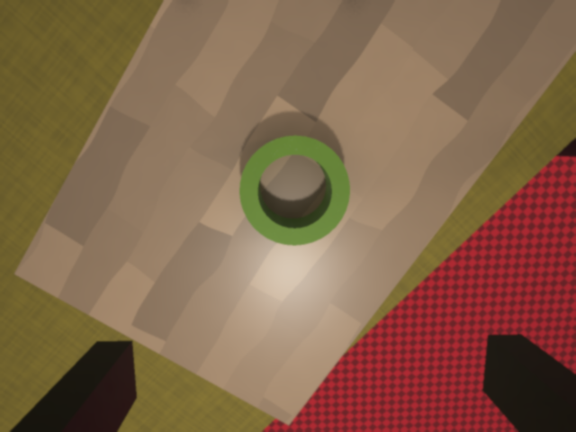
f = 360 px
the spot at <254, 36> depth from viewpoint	38.5 cm
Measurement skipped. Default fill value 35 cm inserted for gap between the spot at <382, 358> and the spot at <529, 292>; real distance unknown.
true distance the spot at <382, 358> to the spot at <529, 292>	59.9 cm
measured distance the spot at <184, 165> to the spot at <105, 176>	8.9 cm
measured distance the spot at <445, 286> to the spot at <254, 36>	122.7 cm
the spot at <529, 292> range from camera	135.9 cm
